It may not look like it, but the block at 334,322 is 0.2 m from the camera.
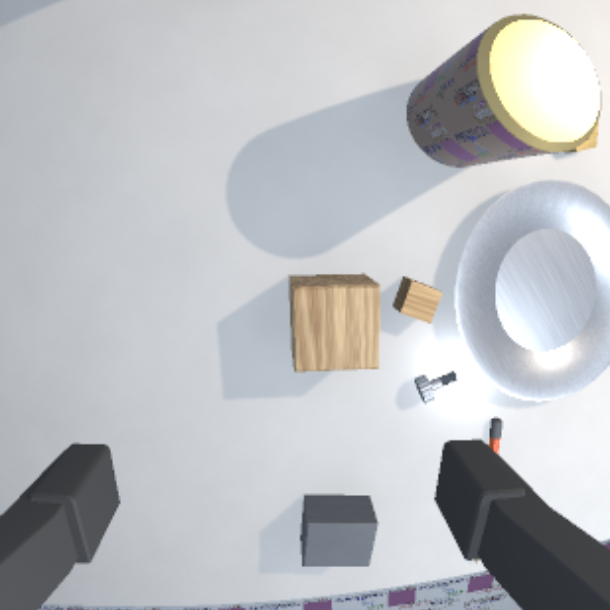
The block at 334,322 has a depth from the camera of 0.2 m.
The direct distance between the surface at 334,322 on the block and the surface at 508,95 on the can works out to 0.115 m.
